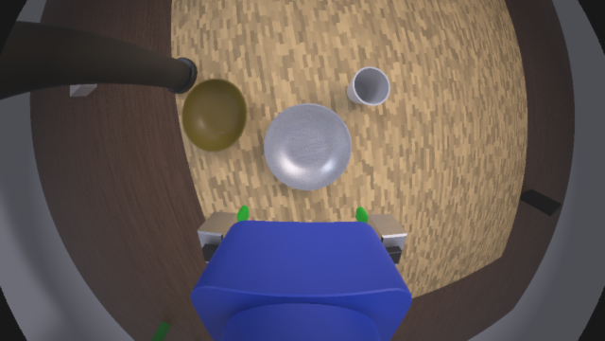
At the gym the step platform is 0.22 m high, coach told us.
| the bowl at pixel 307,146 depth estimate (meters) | 0.43 |
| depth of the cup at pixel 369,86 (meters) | 0.38 |
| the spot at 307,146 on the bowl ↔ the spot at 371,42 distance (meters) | 0.29 |
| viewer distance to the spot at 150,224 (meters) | 1.27 |
